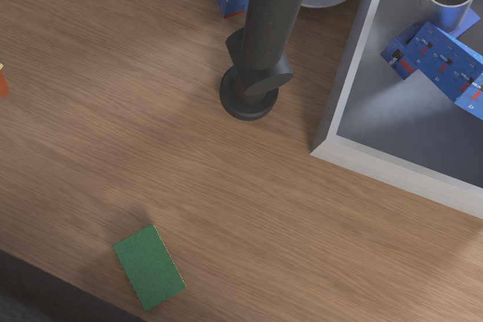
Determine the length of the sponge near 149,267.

11 centimeters.

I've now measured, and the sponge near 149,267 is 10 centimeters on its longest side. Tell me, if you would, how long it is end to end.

10 centimeters.

